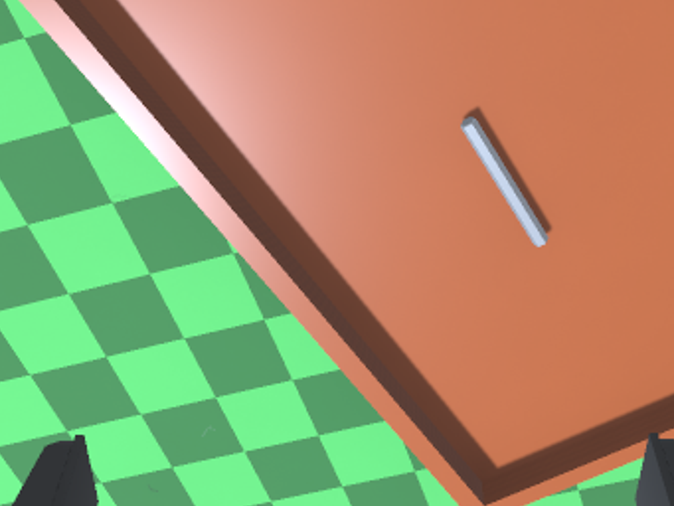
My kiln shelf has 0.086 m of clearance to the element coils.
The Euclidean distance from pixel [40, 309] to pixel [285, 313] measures 0.055 m.
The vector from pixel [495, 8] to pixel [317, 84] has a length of 0.037 m.
